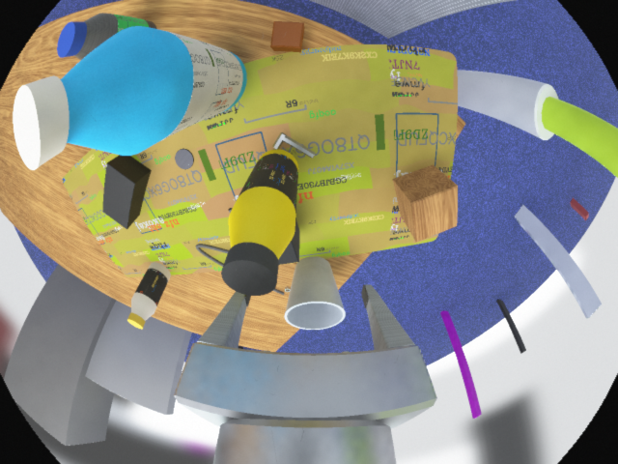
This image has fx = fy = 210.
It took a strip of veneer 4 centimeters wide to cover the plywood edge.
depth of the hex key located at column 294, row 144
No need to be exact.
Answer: 20 centimeters
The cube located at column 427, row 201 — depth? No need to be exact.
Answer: 18 centimeters
